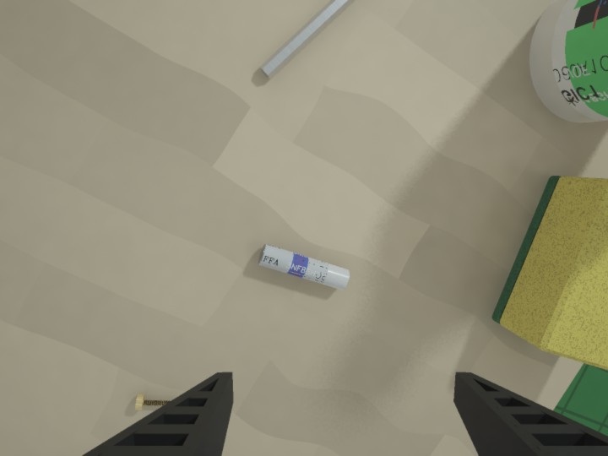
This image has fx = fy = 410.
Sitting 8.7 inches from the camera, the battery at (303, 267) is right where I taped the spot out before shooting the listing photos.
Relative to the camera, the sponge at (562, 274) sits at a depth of 8.6 inches.
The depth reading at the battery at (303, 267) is 8.7 inches.
